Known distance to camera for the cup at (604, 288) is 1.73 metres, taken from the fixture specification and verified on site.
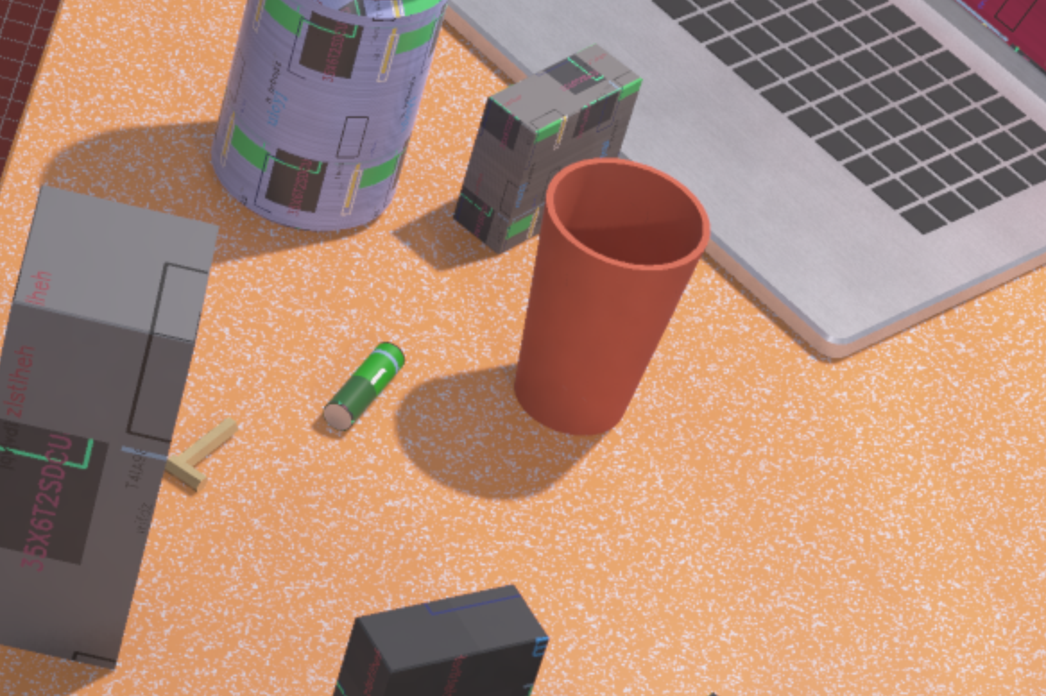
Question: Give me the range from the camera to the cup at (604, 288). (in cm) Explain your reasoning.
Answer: Depth = 173.0 cm (from the question)
So the depth is 173.0 cm.
